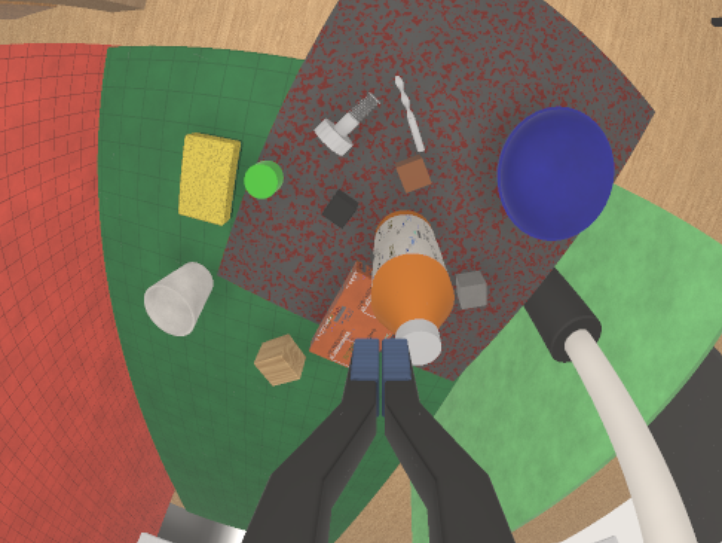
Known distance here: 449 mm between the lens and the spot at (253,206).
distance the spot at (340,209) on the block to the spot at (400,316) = 184 mm
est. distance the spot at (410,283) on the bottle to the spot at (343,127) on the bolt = 201 mm
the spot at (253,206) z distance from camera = 449 mm
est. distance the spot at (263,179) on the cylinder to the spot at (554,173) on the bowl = 390 mm
